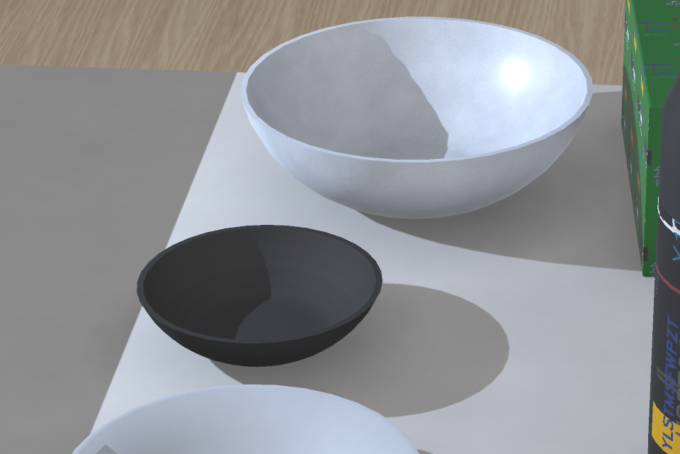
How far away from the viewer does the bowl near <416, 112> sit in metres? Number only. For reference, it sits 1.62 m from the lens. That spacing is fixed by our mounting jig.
1.62
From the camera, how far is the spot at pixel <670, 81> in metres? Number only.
1.43
